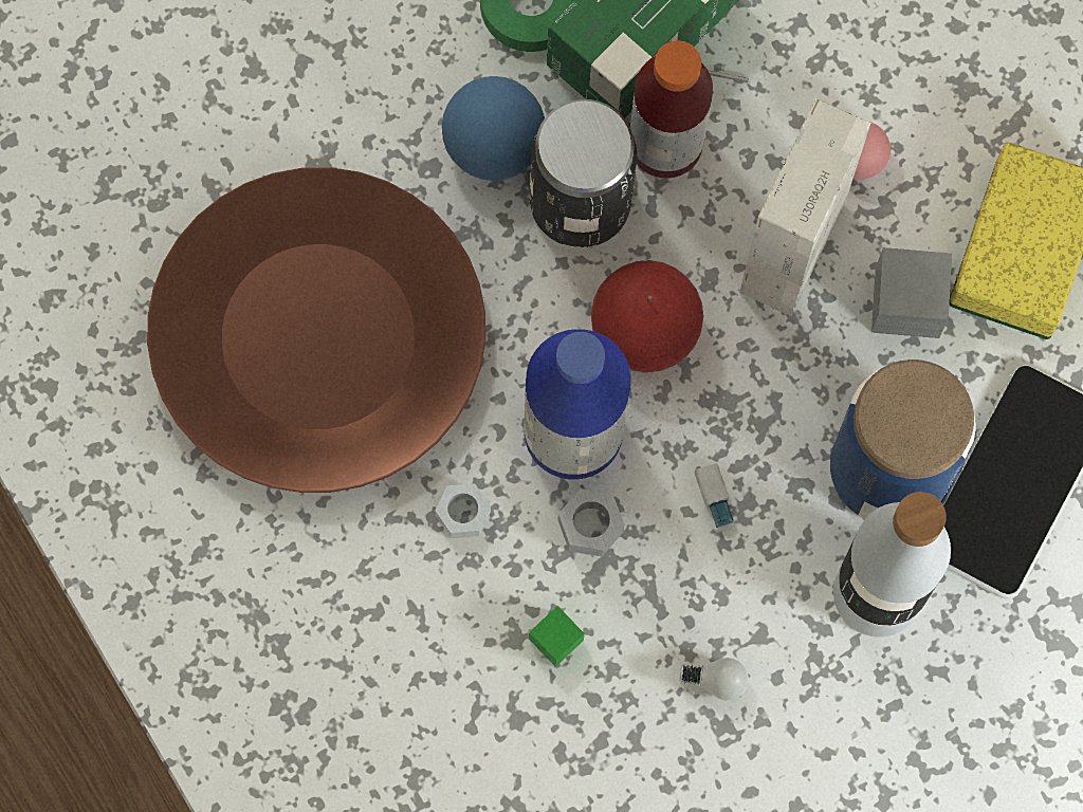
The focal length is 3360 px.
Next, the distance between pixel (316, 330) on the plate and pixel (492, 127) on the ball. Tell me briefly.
roughly 0.18 m

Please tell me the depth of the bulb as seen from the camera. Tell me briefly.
2.19 m, roughly.

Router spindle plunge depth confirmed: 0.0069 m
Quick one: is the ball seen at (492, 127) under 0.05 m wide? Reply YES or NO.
NO

